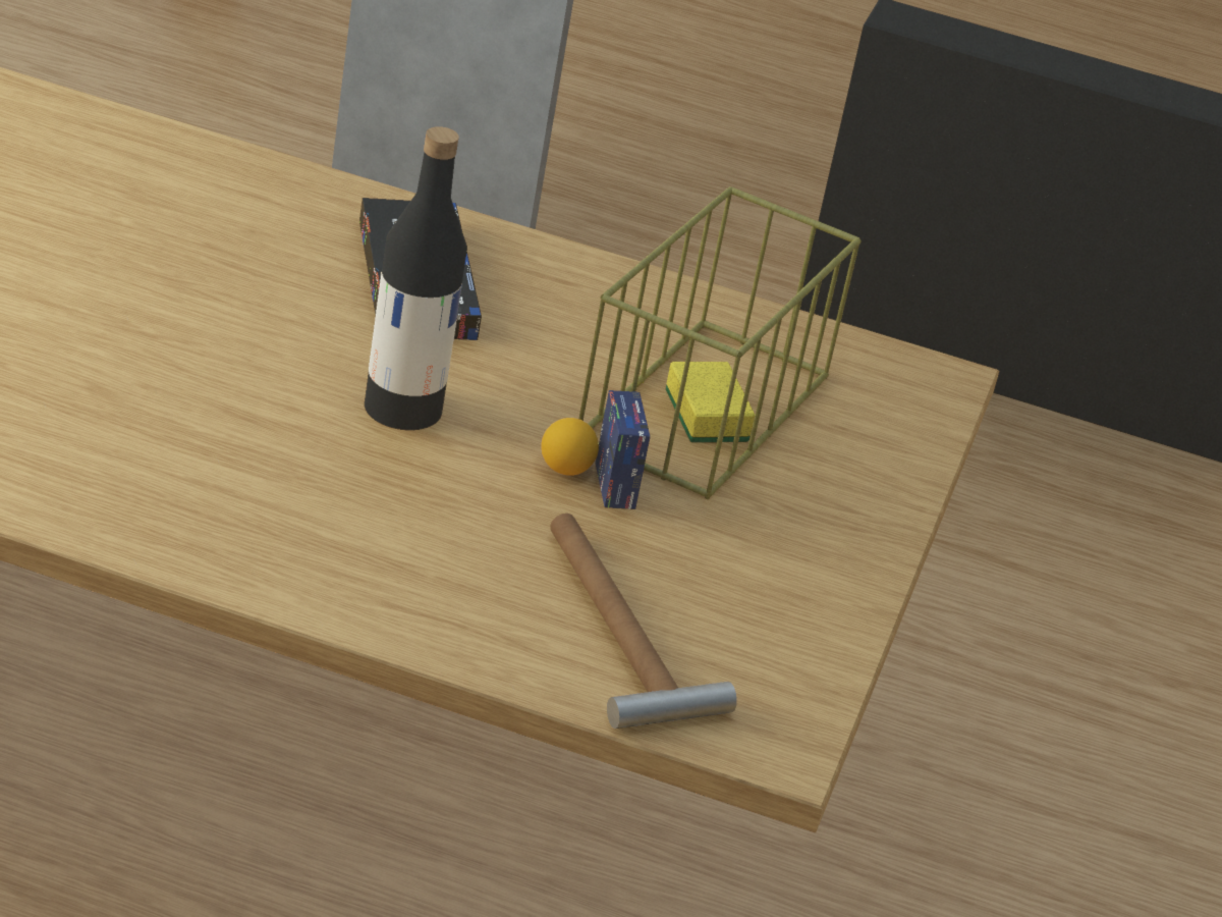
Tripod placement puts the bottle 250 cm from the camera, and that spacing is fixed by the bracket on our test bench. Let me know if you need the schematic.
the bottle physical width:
7 cm
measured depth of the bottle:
250 cm
